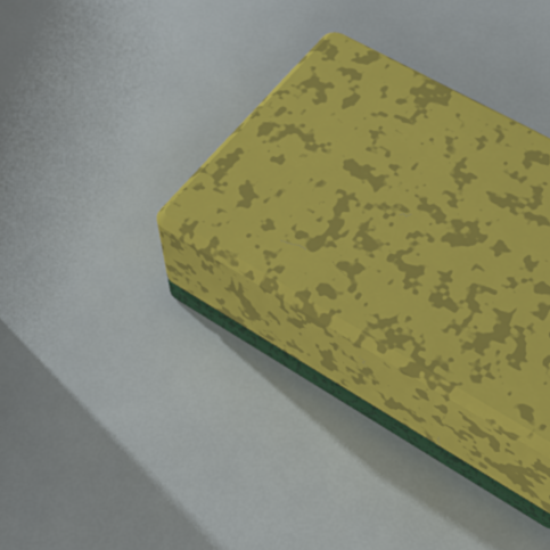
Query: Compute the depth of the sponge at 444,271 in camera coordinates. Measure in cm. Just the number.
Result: 26.2
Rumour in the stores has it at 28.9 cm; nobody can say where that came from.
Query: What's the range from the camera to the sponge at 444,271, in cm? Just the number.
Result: 26.2
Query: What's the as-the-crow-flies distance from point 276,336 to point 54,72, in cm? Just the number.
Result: 10.6
